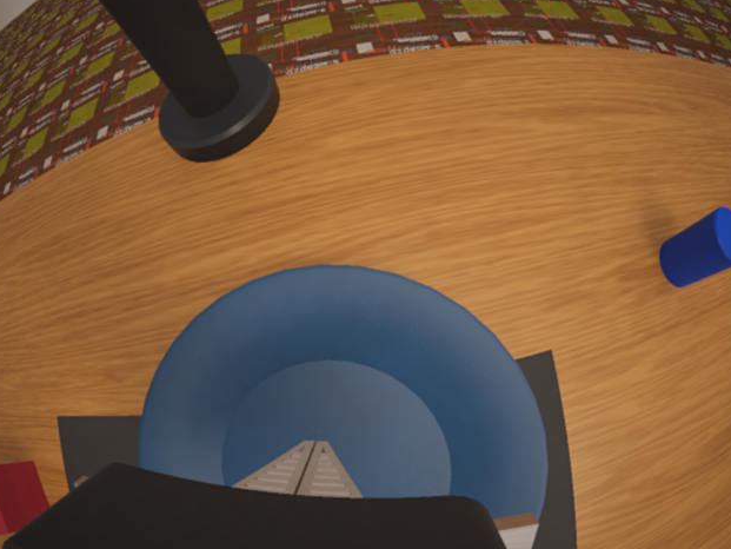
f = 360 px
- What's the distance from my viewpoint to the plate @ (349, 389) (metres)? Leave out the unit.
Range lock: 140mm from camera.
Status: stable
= 0.14
